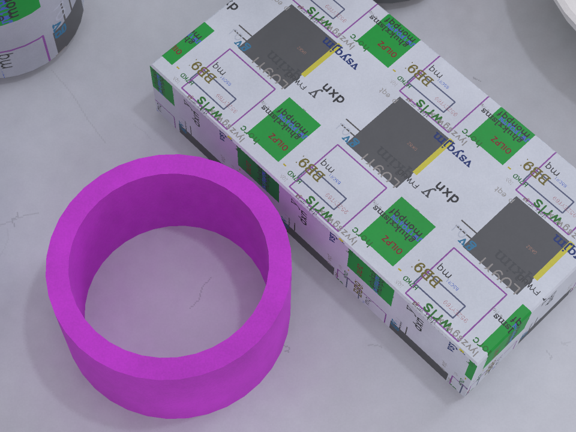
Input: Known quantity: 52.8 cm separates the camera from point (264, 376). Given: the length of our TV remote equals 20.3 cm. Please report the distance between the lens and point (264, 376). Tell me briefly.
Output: The depth is 52.8 cm.
